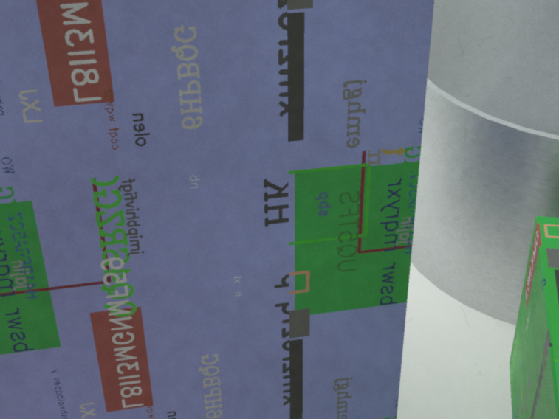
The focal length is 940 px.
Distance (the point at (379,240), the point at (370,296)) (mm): 20
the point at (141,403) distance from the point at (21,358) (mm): 38
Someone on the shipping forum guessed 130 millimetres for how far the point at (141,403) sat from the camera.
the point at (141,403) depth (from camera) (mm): 273
